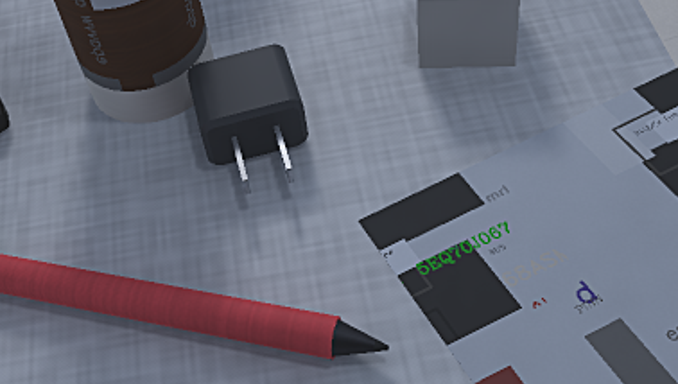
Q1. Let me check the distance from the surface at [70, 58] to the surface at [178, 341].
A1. about 123 mm

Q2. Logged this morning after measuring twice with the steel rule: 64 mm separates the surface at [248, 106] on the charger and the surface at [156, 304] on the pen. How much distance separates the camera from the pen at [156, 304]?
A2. about 256 mm

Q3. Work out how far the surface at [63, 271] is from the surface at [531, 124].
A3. about 140 mm

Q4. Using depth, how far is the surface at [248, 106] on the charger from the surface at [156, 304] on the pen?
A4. 64 mm

